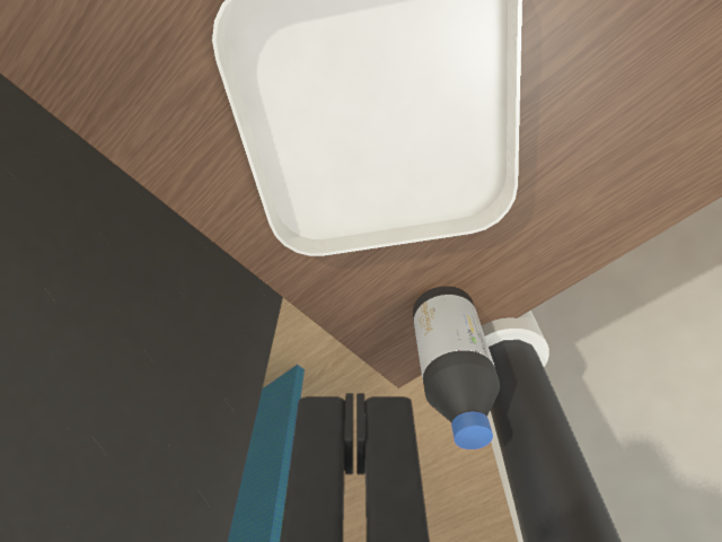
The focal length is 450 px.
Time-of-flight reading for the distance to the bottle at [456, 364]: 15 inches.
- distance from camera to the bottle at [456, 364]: 15 inches
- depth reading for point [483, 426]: 13.8 inches
